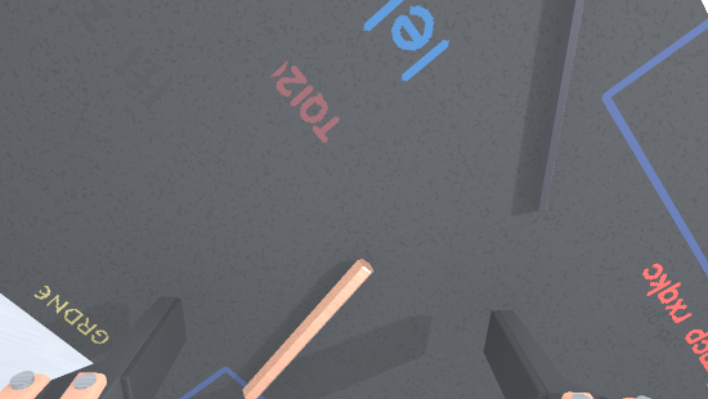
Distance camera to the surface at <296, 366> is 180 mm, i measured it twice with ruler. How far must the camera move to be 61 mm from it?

119 mm

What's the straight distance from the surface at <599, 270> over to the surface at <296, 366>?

133 mm

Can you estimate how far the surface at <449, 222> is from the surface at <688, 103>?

89 mm

